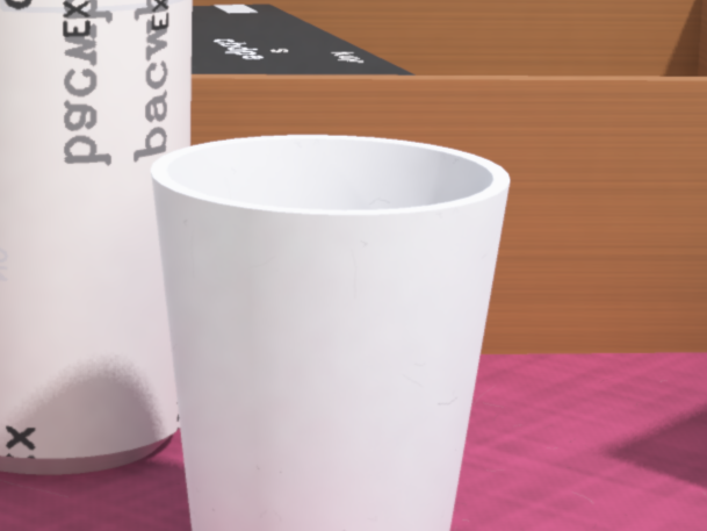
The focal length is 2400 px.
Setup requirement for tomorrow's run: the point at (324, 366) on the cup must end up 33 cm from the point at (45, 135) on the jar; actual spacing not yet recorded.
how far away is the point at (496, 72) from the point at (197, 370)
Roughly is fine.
About 39 cm.
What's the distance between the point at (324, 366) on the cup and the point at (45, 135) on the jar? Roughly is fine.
About 11 cm.
